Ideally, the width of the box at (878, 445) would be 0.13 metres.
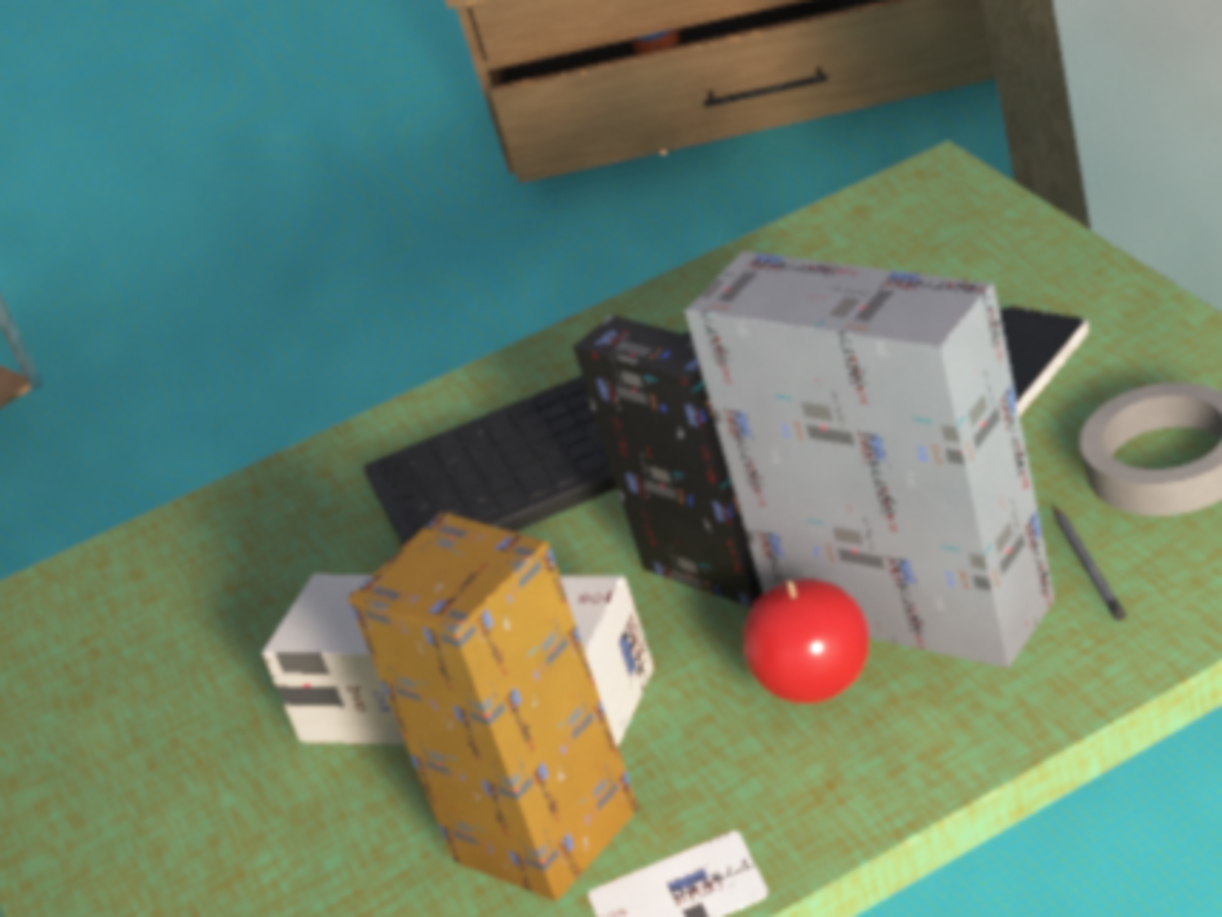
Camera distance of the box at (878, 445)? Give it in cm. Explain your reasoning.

Actual size: about 17.1 cm
Edges: (737, 486), (1020, 431)
Size in pixels = sqrt((1020 - 737)^2 + (486 - 431)^2) = 288 px
Focal length: about 2410 px
Distance = focal length * actual size / size in pixels = 2410 * 17.1 / 288 = 143.1 cm
